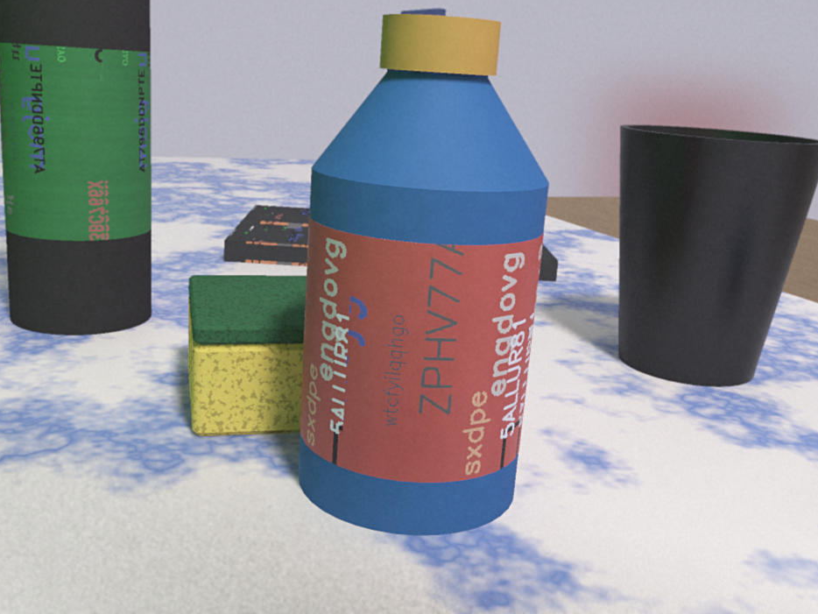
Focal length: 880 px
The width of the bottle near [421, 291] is 5.9 centimeters.
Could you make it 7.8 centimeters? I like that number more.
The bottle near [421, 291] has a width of 5.9 centimeters.
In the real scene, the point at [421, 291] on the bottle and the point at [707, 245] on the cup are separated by 16.8 centimeters, point to point.
